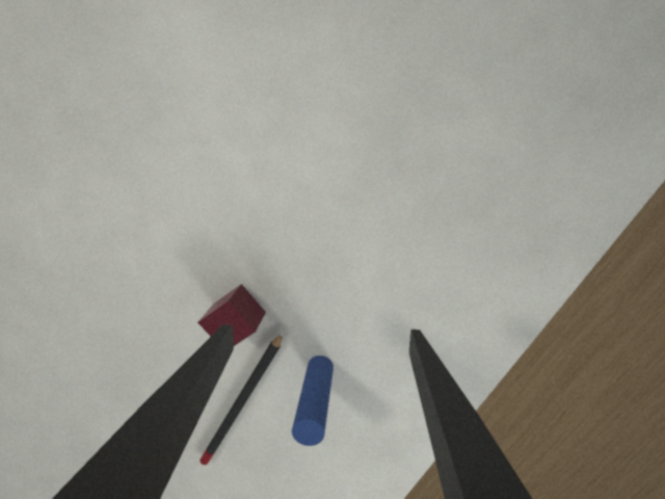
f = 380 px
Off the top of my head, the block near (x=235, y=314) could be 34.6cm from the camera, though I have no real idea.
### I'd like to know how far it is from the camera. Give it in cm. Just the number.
25.2

